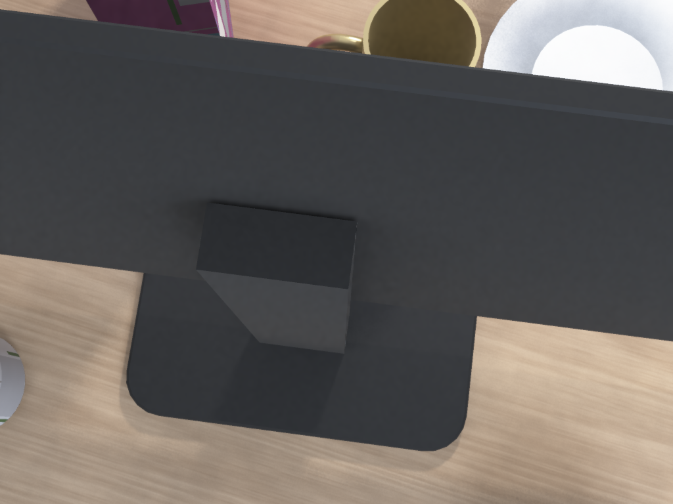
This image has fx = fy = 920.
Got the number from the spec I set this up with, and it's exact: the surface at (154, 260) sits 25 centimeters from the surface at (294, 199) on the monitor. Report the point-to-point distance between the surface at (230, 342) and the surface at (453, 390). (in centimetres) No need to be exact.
19 centimeters

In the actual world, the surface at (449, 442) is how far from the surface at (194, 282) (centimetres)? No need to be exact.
25 centimeters

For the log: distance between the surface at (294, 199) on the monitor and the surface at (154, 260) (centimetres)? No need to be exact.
25 centimeters

